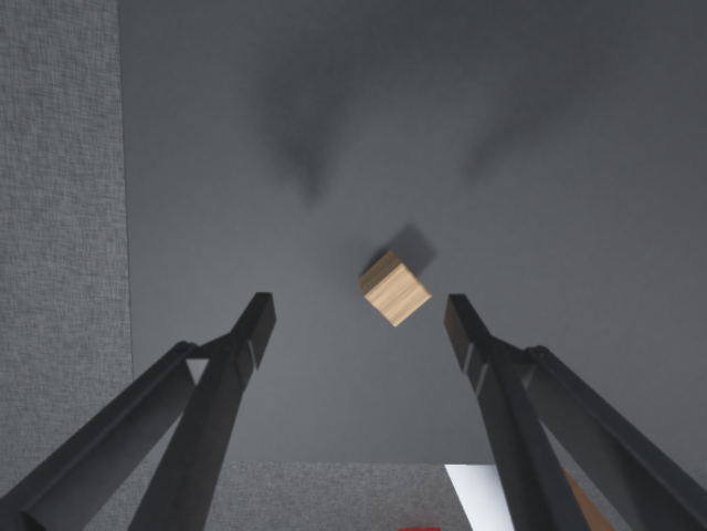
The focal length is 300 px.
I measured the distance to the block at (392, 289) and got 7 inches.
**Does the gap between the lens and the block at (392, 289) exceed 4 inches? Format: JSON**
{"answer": true}

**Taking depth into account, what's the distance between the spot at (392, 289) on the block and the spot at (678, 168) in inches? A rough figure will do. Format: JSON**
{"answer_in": 9}

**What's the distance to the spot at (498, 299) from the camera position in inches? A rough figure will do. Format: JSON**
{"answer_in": 9}

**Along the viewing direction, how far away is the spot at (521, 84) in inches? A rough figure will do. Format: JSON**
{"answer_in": 7}

